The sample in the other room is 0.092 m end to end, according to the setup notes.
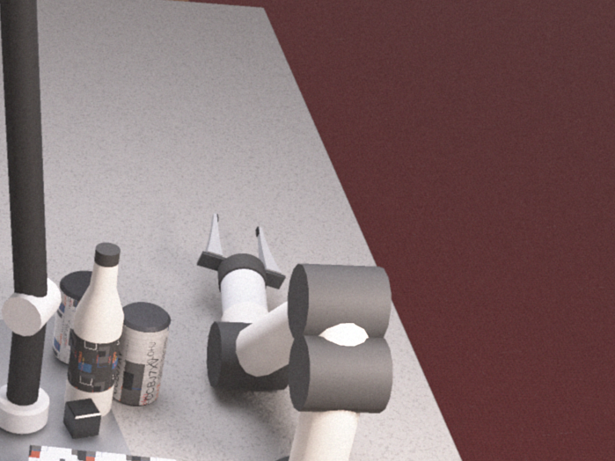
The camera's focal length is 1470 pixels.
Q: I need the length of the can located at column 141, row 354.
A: Roughly 0.13 m
